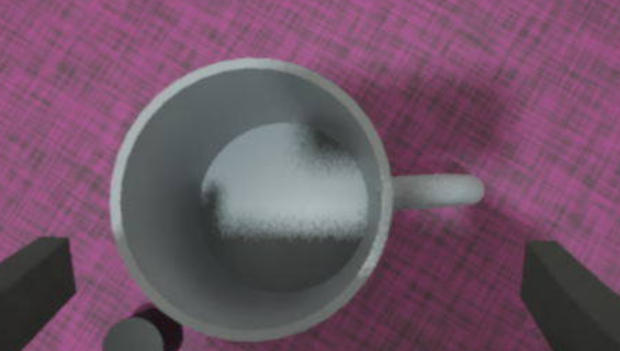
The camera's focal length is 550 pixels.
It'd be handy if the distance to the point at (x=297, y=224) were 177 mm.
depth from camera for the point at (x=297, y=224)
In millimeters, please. 253 mm
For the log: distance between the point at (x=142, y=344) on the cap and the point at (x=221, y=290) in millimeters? 43 mm
